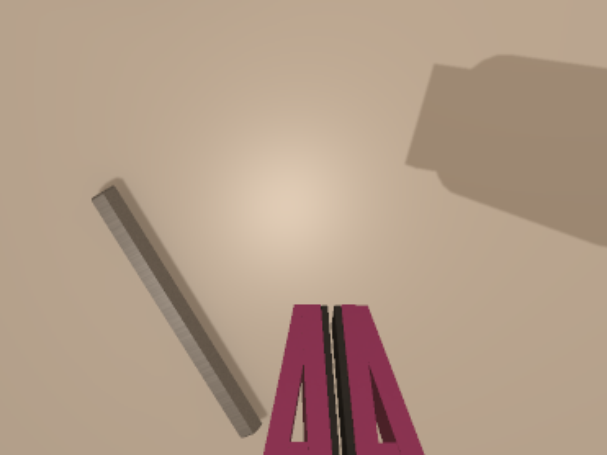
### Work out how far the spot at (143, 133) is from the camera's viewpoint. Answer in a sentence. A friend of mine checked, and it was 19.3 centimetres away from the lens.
The distance between the lens and the spot at (143, 133) is 19.3 centimetres.

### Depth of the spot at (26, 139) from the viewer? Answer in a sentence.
The camera is separated from the spot at (26, 139) by 20 centimetres.

